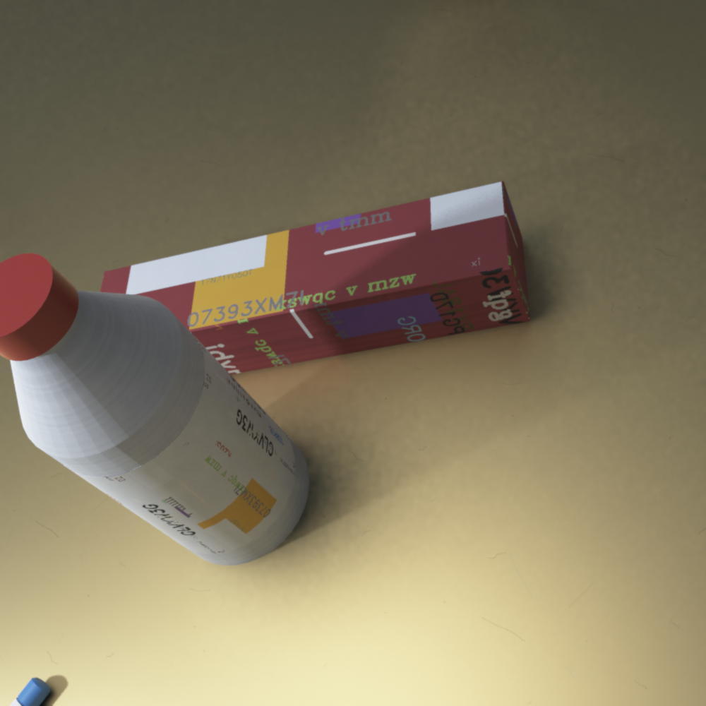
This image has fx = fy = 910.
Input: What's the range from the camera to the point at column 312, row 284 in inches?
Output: 15.1 inches
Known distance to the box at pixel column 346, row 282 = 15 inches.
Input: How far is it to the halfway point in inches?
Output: 7.5 inches
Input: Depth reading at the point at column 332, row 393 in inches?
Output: 15.9 inches
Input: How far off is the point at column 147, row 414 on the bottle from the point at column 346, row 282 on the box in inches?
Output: 4.8 inches
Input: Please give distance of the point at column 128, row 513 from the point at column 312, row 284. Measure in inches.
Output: 5.2 inches
